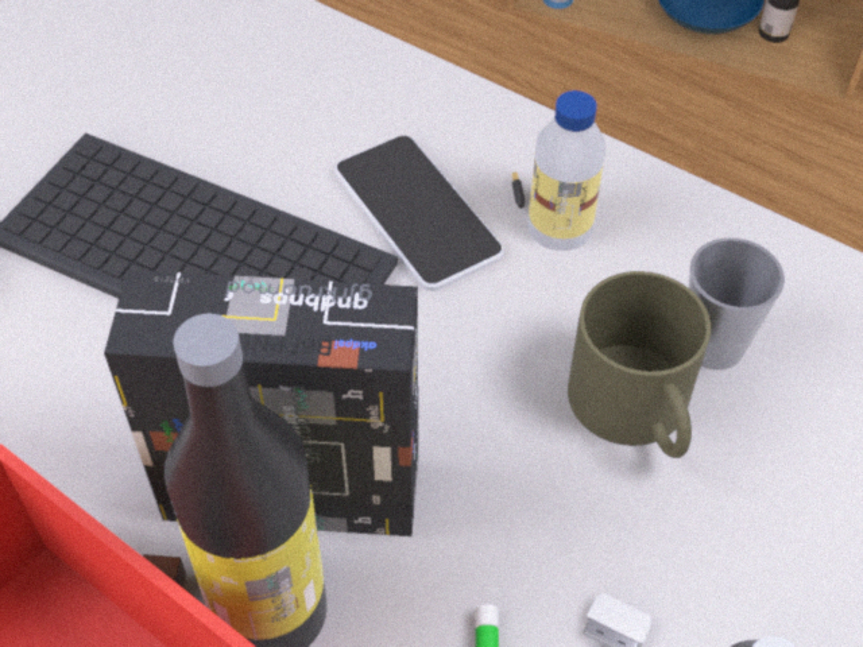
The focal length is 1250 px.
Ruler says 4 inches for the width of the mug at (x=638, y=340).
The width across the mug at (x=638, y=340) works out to 4 inches.
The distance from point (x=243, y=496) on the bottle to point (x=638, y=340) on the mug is 18.6 inches.
